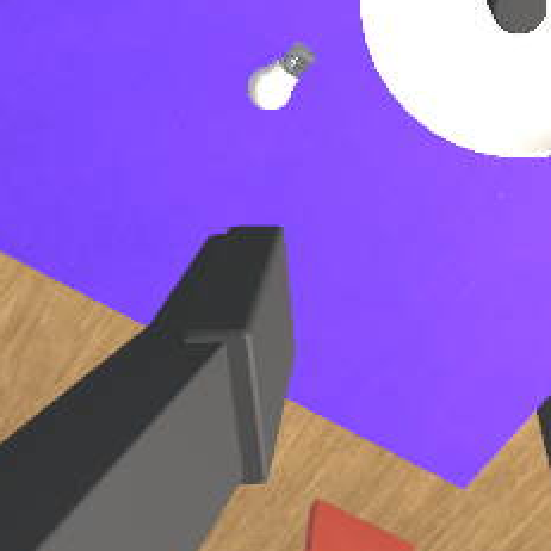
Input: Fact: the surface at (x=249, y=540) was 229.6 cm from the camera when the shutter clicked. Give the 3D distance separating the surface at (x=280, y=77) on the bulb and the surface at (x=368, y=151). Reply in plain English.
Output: 8.1 cm
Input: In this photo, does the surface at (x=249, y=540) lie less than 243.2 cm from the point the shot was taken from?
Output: Yes
